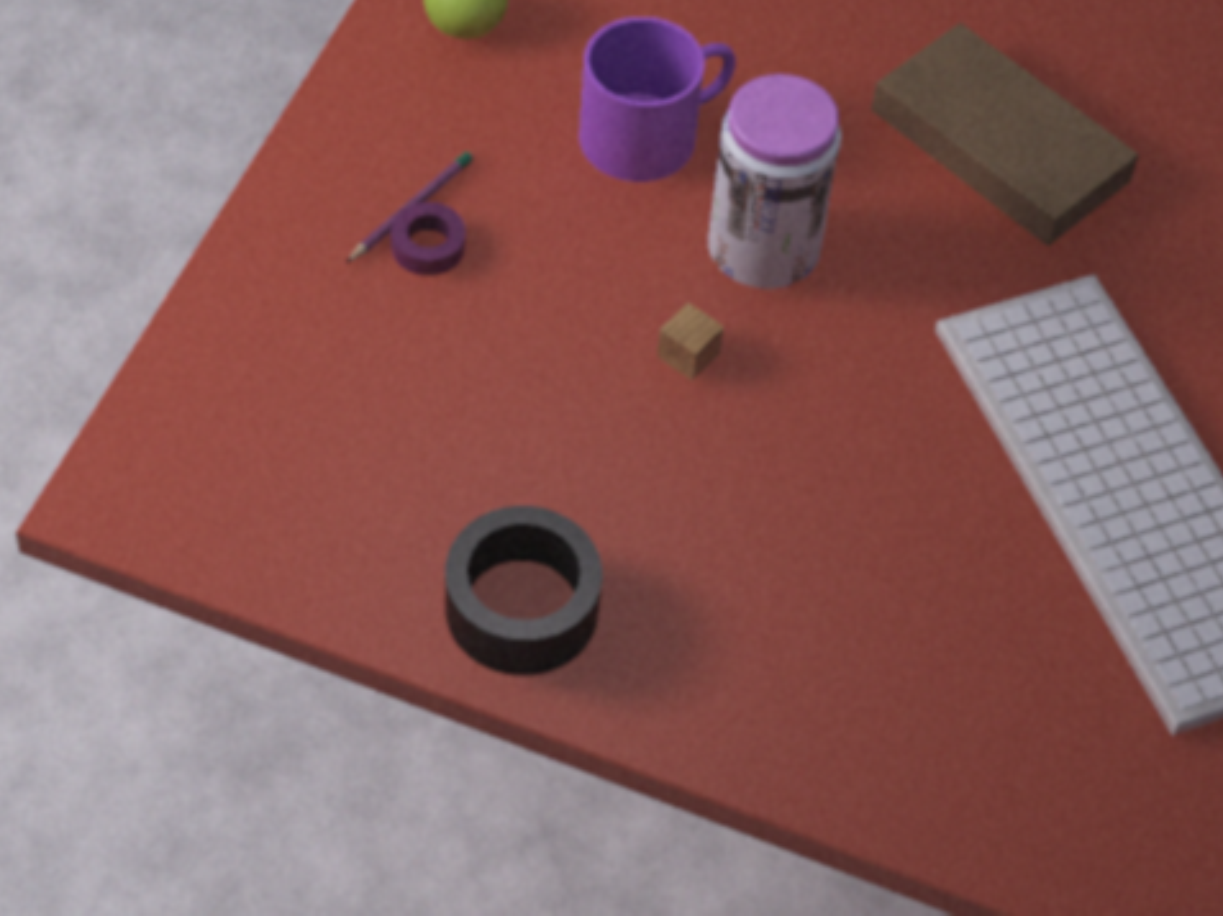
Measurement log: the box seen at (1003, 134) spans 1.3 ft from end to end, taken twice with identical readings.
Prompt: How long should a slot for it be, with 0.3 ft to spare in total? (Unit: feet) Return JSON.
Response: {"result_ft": 1.6}

